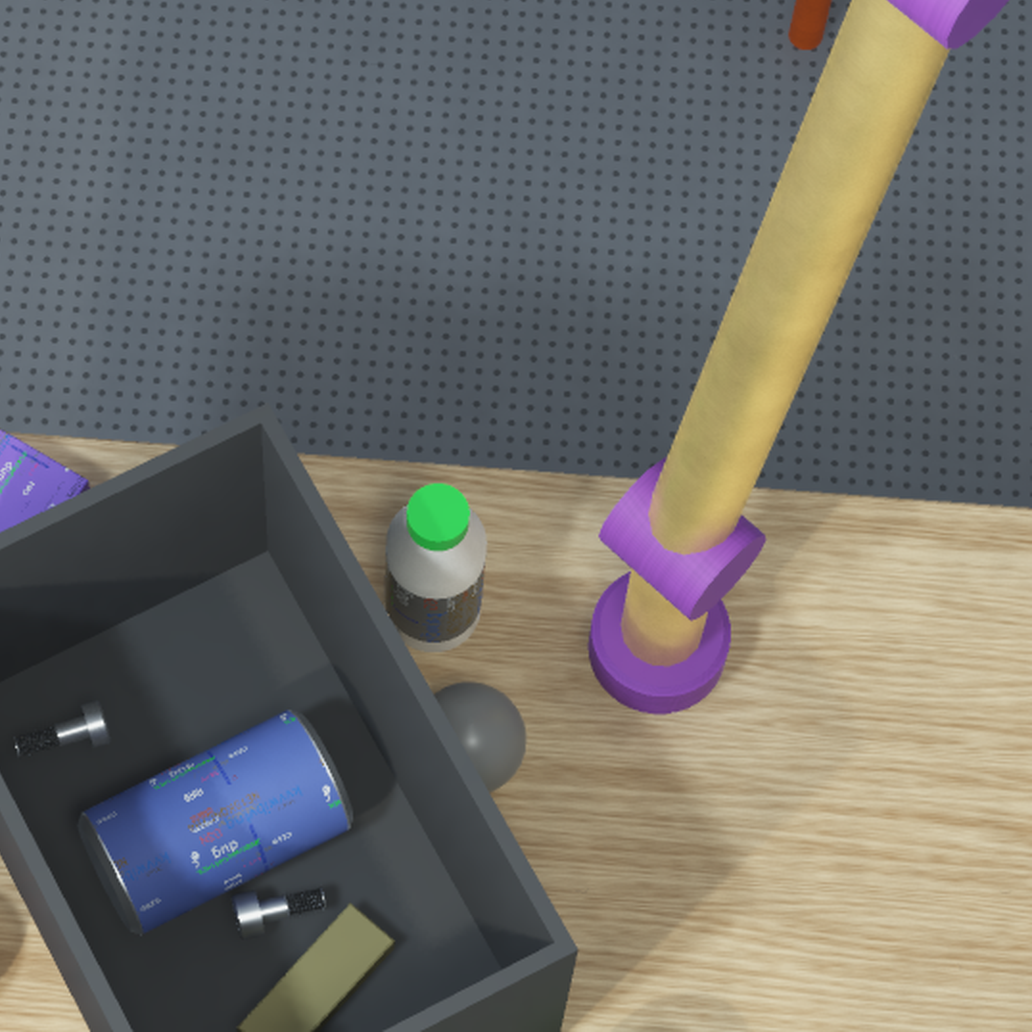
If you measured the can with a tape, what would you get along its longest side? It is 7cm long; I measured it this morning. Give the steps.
Real size = 7.0 cm, as given
So the length is 7.0 cm.
